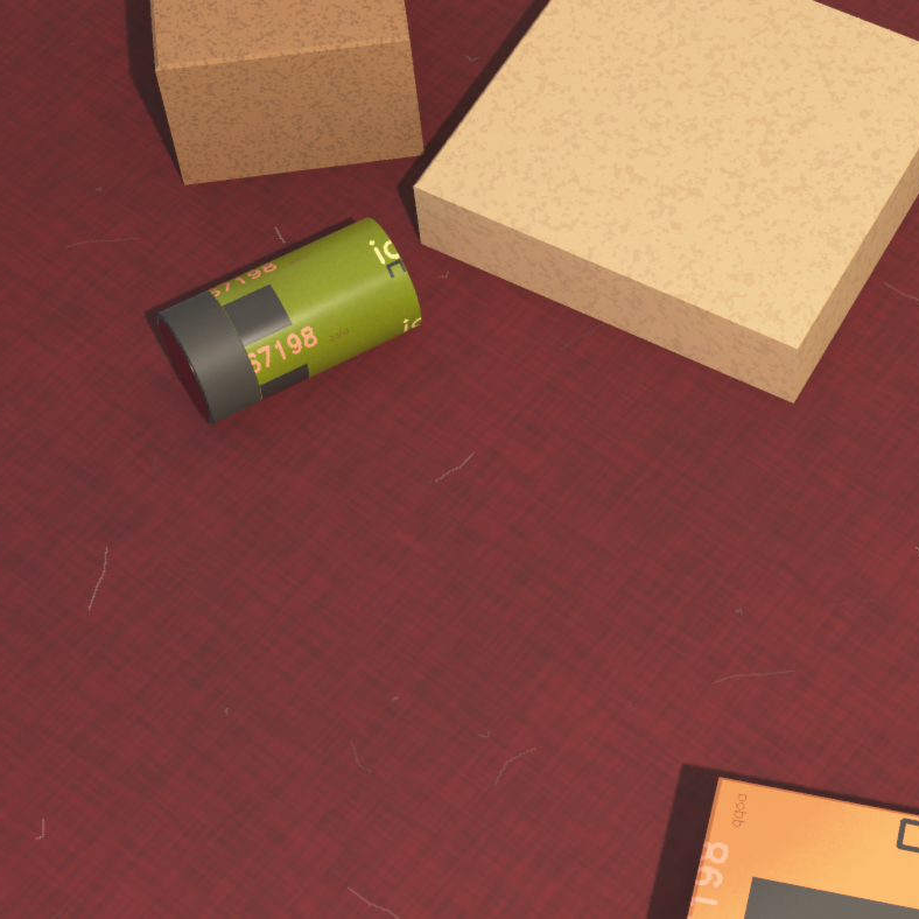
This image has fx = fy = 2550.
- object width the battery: 1 inch
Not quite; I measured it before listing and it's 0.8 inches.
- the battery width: 0.8 inches
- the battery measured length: 1.6 inches
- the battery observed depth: 16.8 inches
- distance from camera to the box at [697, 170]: 17.6 inches
